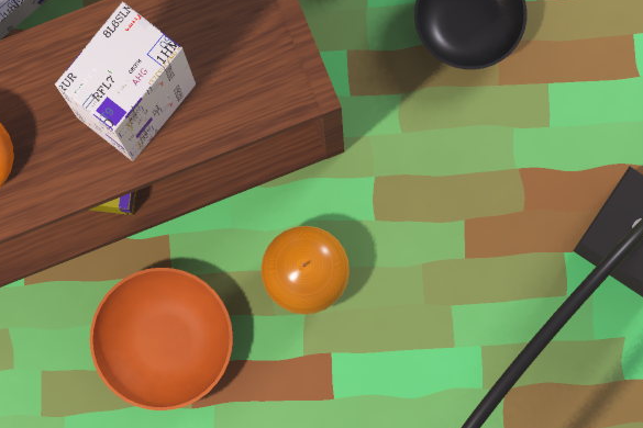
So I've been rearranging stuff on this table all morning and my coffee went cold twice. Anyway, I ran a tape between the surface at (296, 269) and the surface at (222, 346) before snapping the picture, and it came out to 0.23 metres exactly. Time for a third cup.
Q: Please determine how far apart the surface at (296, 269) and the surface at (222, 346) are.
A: Taking depth into account, the surface at (296, 269) and the surface at (222, 346) are 0.23 metres apart.
